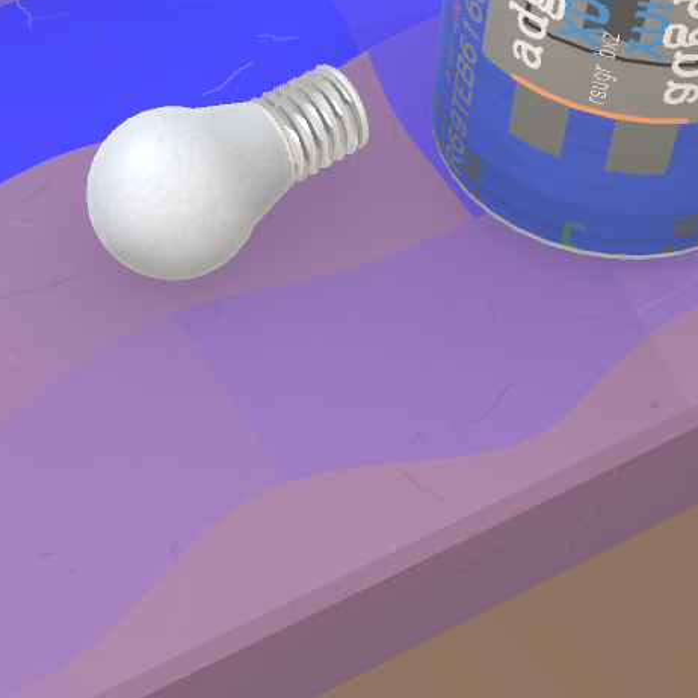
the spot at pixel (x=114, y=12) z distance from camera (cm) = 26.2
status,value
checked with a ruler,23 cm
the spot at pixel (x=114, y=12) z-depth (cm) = 23
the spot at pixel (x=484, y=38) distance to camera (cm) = 18.6
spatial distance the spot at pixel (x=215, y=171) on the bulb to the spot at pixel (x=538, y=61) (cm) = 3.9
